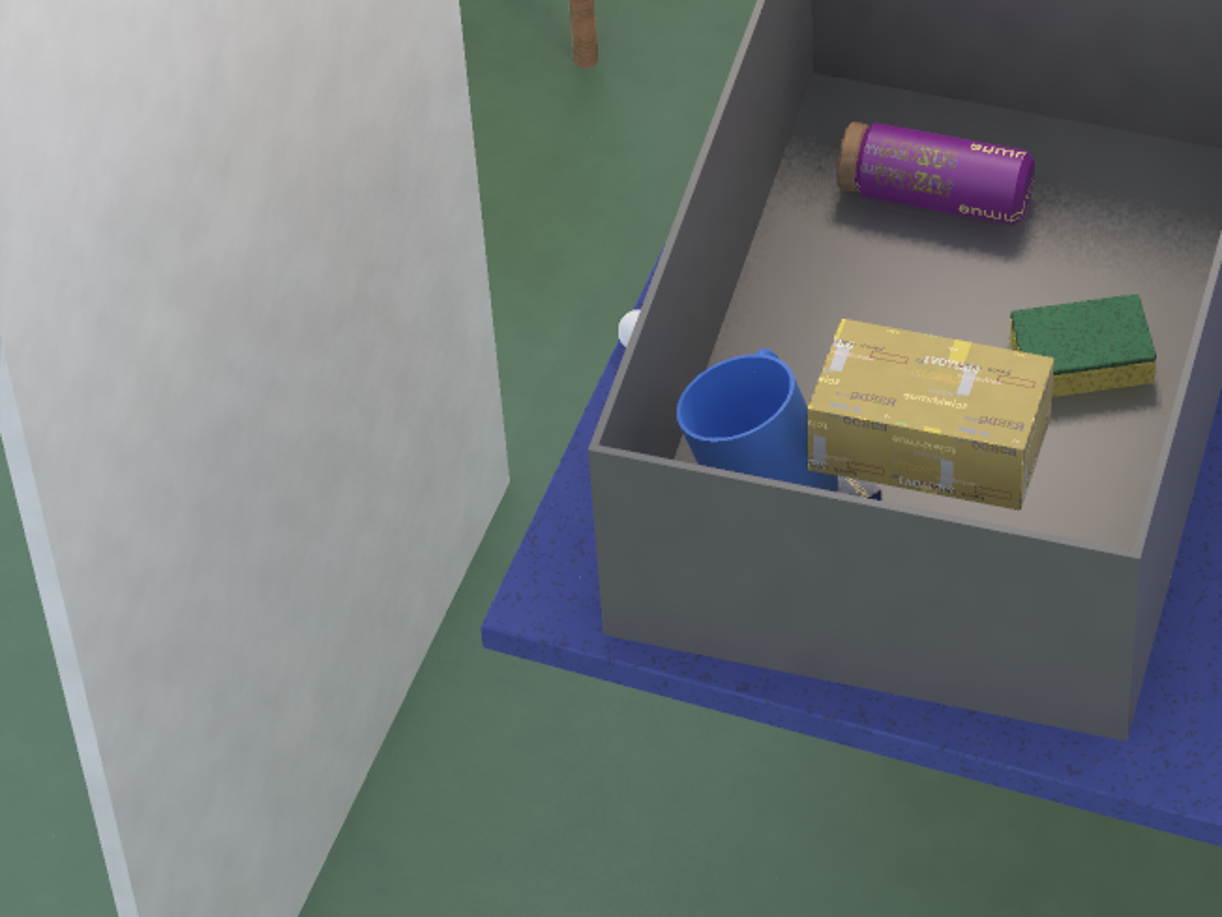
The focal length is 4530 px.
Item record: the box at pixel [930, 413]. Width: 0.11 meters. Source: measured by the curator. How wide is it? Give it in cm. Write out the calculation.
Real size = 11.0 cm, as given
Answer: 11.0 cm
